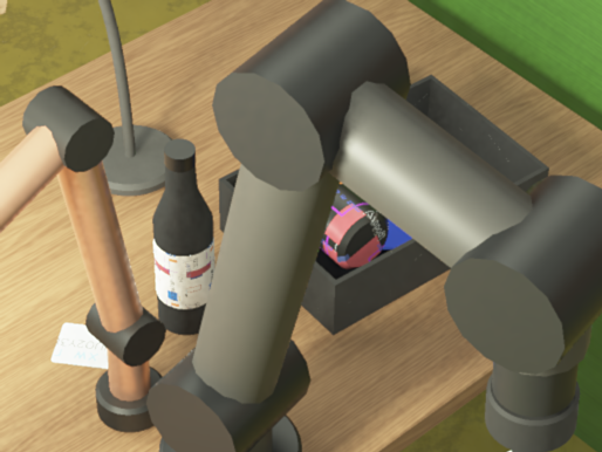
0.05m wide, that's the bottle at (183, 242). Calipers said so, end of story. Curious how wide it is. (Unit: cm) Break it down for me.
Physical span = 5.0 cm (as stated)
So the width is 5.0 cm.
